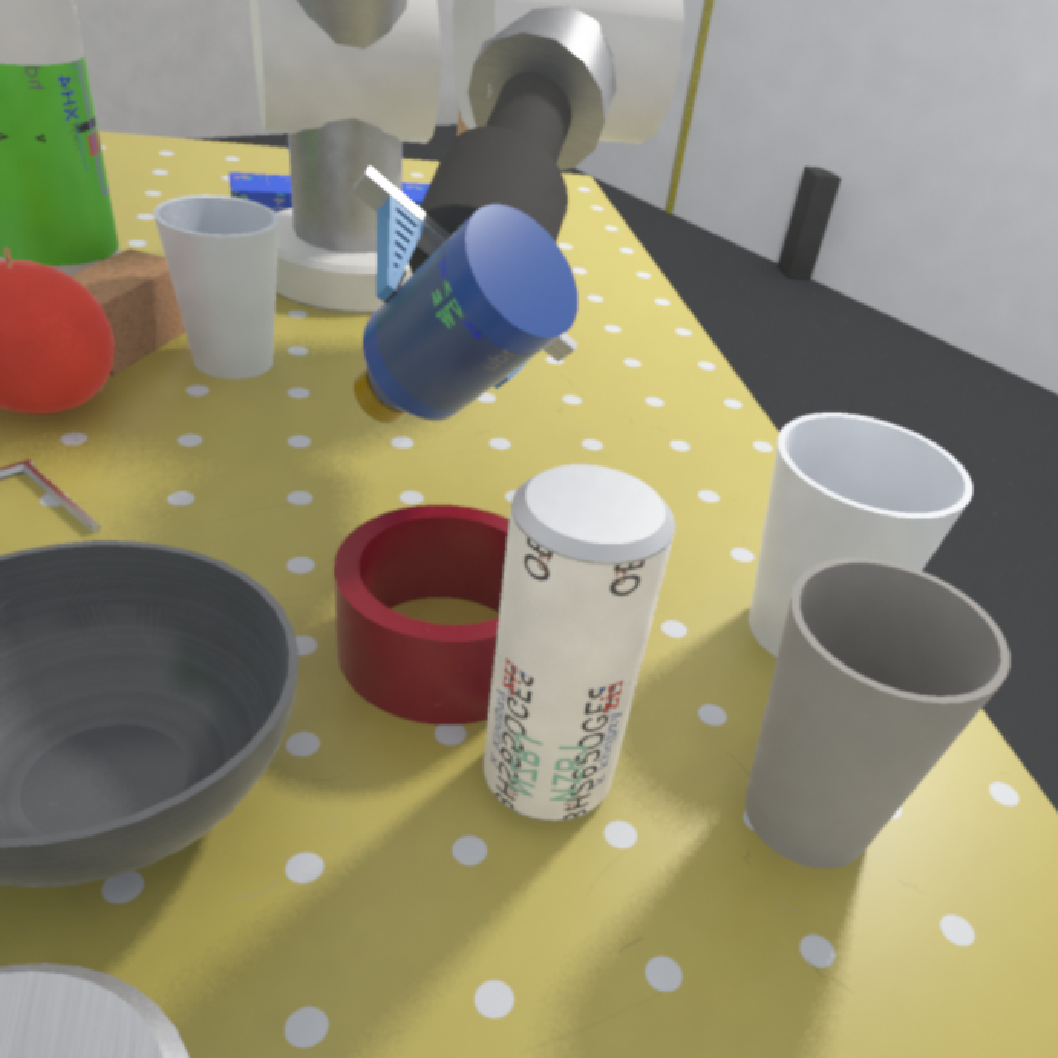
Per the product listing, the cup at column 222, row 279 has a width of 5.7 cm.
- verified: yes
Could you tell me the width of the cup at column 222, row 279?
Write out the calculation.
True size = 5.7 cm (given)
Answer: 5.7 cm
